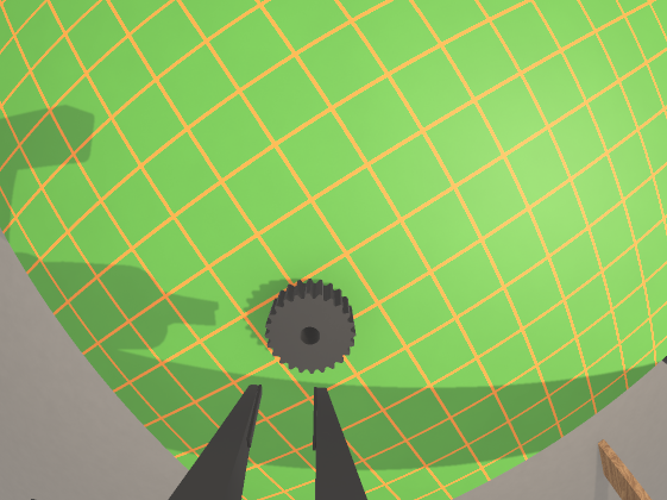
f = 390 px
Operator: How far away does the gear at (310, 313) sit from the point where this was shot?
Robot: About 0.191 metres.
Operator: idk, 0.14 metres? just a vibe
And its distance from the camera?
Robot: About 0.191 metres.
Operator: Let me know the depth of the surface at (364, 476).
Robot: About 0.251 metres.
